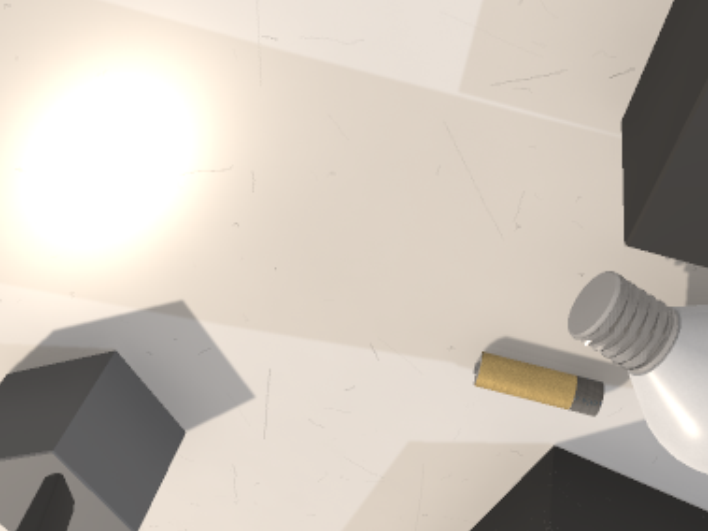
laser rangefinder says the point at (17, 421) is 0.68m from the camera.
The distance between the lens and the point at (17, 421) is 0.68m.
